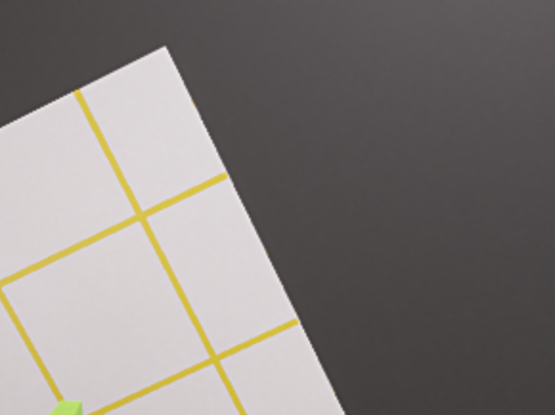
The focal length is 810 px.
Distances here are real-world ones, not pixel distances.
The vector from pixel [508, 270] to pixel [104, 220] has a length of 12.4 cm.
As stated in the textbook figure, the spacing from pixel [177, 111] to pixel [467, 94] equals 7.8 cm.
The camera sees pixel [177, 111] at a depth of 21.9 cm.
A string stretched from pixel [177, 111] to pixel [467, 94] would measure 7.8 cm.
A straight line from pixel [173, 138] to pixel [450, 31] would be 7.9 cm long.
